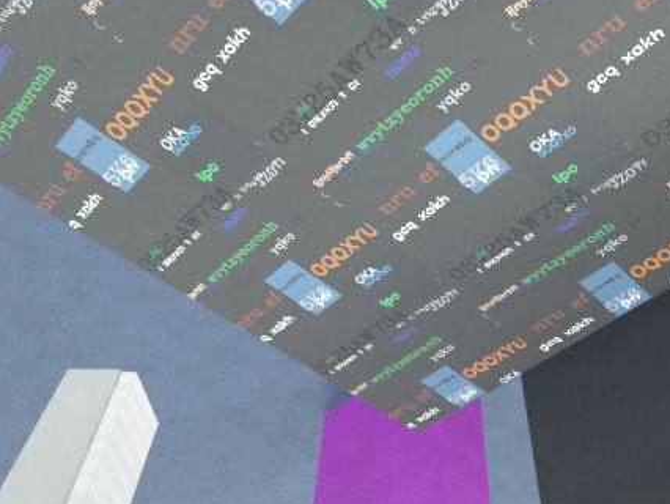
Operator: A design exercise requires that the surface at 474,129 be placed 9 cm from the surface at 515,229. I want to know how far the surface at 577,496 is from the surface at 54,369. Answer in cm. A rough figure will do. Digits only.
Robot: 151
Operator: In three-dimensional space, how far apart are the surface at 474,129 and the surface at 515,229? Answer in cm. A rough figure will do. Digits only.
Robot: 8
